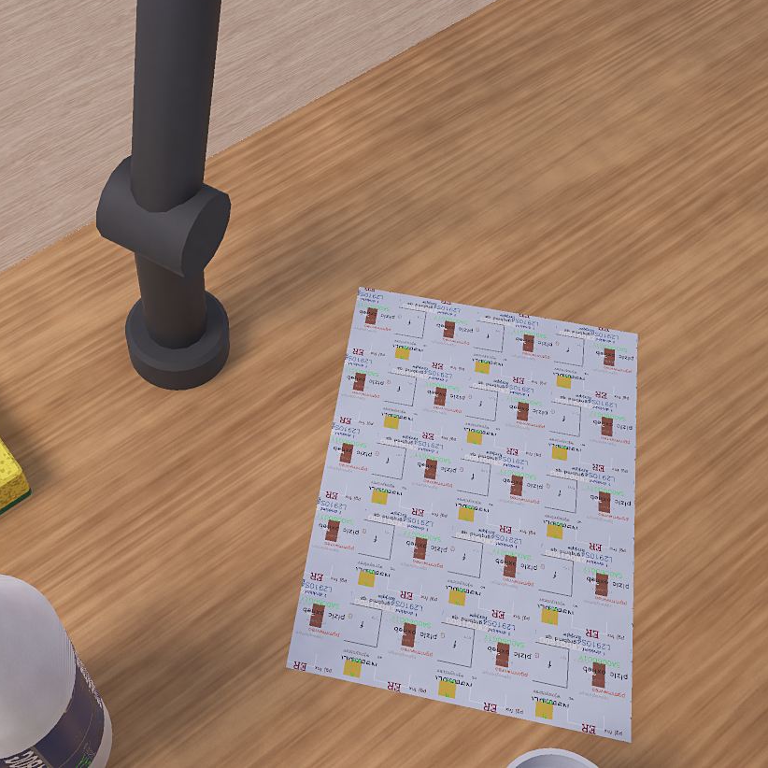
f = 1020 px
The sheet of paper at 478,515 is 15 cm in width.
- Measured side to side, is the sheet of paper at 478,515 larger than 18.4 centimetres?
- No.
